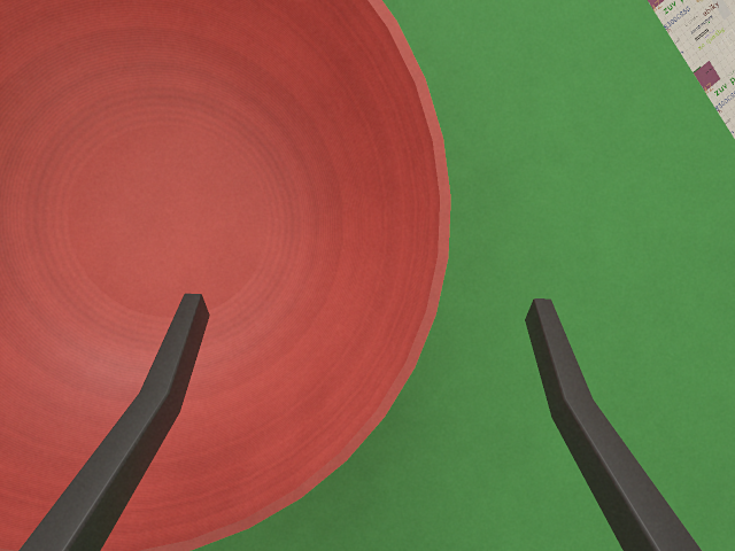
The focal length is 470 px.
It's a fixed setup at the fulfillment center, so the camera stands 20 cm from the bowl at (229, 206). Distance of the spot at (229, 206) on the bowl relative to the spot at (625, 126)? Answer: A straight line from the spot at (229, 206) on the bowl to the spot at (625, 126) would be 19 cm long.
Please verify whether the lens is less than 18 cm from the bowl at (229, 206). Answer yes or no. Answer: No
